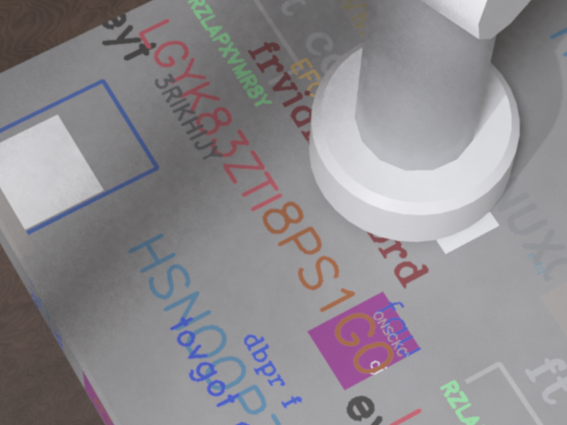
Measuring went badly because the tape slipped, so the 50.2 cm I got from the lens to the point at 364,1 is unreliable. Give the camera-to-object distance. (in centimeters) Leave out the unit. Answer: 102.2
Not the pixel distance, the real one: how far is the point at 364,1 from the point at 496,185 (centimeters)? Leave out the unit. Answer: 12.6
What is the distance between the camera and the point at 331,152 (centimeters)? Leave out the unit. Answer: 94.8
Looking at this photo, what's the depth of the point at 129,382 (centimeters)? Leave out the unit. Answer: 93.6
